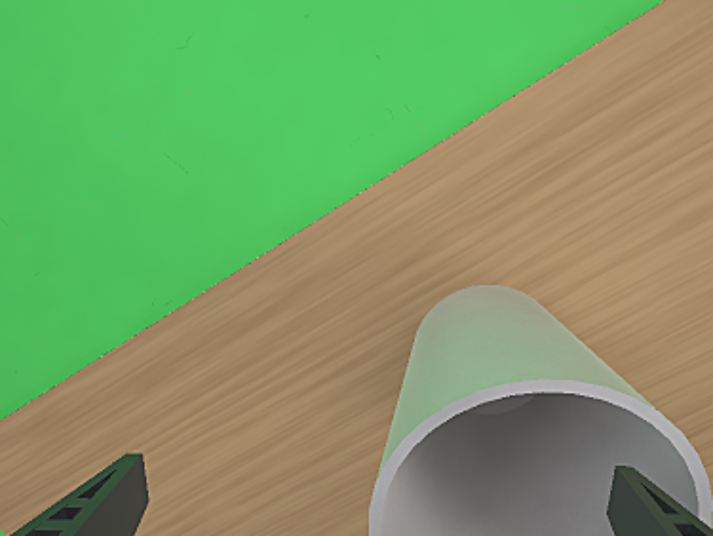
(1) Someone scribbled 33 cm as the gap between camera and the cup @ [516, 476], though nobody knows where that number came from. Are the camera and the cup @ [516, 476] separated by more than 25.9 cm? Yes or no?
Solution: no
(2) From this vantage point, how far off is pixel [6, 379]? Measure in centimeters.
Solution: 23.9 cm
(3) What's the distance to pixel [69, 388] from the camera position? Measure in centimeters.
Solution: 23.5 cm
